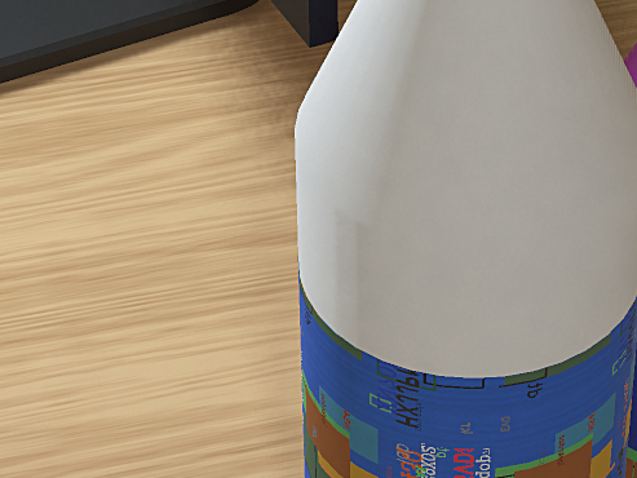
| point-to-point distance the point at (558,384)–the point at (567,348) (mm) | 10 |
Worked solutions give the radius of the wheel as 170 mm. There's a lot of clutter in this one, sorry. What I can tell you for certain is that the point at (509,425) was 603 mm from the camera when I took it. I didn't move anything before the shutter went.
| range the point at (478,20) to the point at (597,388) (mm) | 103 |
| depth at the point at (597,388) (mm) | 611 |
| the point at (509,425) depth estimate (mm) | 603 |
